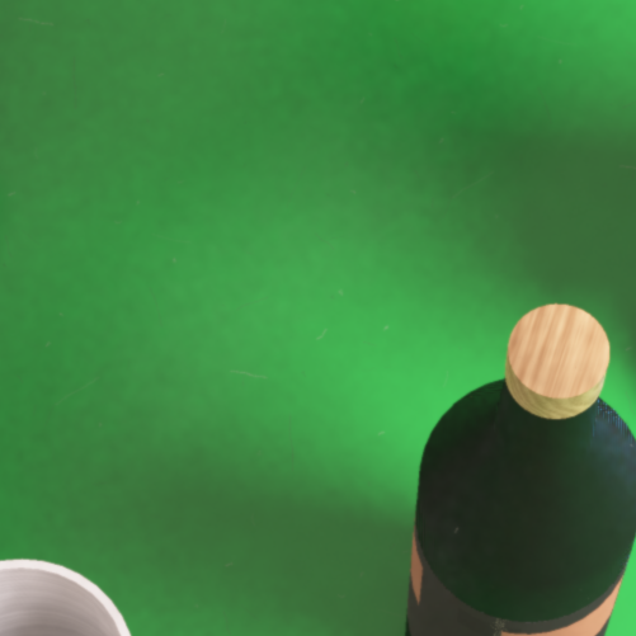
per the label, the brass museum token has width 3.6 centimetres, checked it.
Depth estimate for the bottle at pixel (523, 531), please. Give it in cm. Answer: Measured from the camera, the bottle at pixel (523, 531) is 91.3 centimetres away.
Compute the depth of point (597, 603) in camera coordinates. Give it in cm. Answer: The range from the camera to point (597, 603) is 97.5 centimetres.
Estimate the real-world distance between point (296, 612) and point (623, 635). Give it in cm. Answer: From point (296, 612) to point (623, 635) it is 12.9 centimetres.
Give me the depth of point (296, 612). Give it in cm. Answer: Point (296, 612) sits 112.3 centimetres from the camera.
